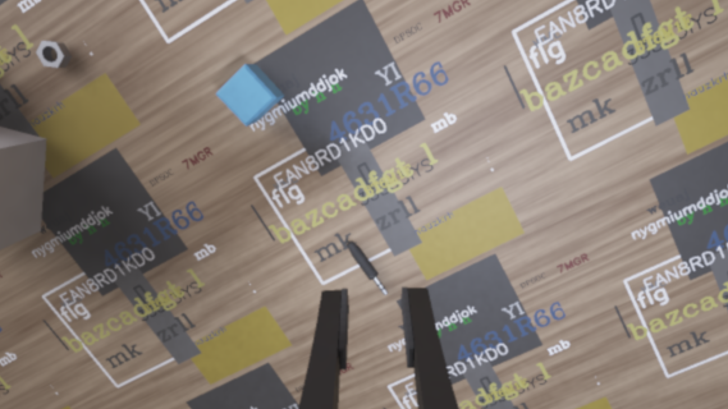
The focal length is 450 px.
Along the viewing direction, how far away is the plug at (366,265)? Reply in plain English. The camera is separated from the plug at (366,265) by 27 cm.
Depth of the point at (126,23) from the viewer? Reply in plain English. The range from the camera to the point at (126,23) is 24.3 cm.
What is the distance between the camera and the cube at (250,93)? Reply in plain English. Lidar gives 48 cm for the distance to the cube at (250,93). The cube at (250,93) has a depth from the camera of 48 cm.
